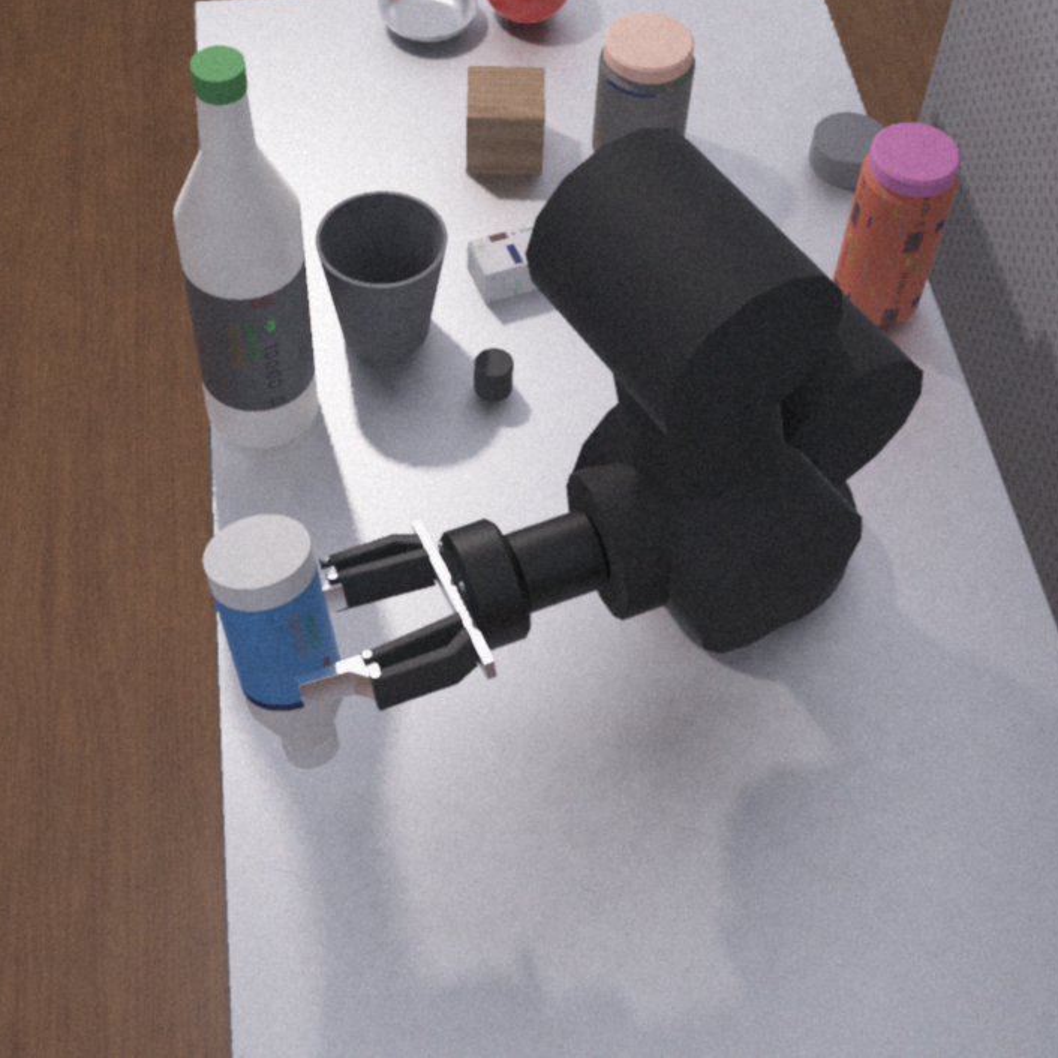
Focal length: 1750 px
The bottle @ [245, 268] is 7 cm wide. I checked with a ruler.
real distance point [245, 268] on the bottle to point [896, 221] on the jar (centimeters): 42
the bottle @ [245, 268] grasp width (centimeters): 7
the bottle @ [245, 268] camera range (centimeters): 99
